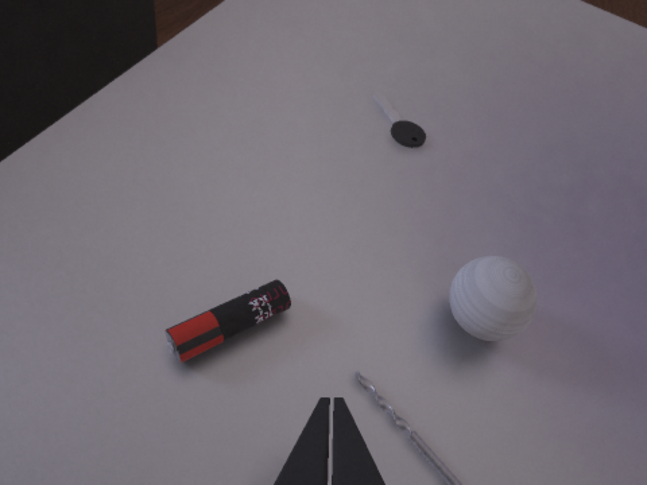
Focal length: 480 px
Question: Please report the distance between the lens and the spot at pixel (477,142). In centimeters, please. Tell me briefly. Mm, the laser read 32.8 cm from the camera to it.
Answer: 32.8 centimetres, as you mentioned.

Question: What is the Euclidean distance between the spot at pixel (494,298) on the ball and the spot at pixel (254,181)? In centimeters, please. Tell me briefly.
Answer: 13.9 centimetres

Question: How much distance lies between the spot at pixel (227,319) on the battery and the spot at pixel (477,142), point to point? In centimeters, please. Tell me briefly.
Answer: I get 22.1 centimetres.

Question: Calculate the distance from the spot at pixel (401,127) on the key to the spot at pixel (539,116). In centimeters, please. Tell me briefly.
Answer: 13.1 centimetres

